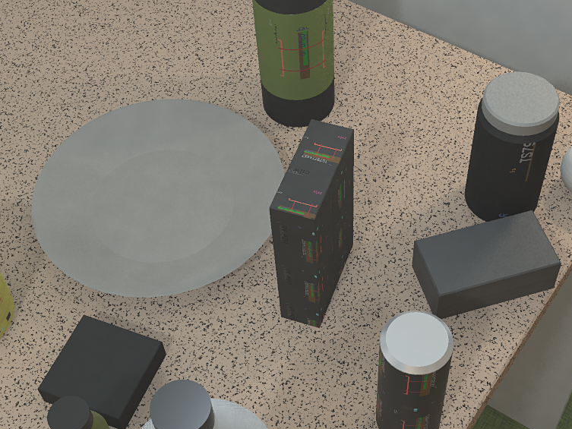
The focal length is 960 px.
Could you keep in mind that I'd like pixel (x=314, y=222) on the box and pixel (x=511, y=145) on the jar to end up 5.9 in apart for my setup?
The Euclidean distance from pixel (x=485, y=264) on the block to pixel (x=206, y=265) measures 9.9 in.
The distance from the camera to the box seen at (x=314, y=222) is 28.4 in.
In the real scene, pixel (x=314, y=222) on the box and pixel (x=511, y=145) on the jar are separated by 8 in, point to point.
